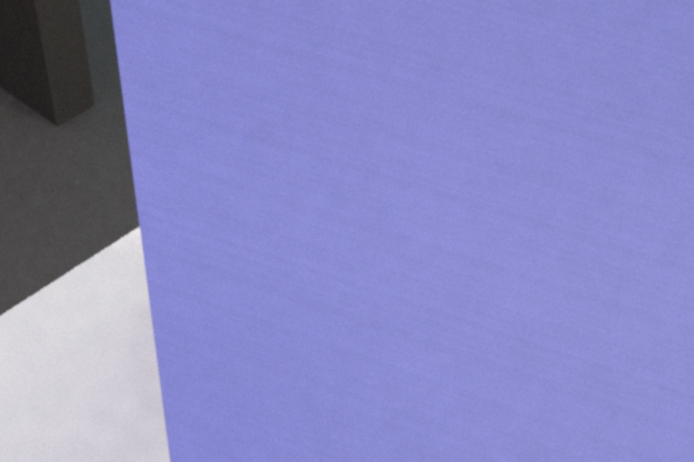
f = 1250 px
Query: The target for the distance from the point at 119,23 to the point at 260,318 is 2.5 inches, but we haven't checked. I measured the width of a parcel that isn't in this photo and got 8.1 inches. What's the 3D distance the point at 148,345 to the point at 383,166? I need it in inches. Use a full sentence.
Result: Measured in 3D, the distance from the point at 148,345 to the point at 383,166 is 17.1 inches.
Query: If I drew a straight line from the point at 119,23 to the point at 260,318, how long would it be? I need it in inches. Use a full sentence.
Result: The straight-line distance between the point at 119,23 and the point at 260,318 is 3.1 inches.
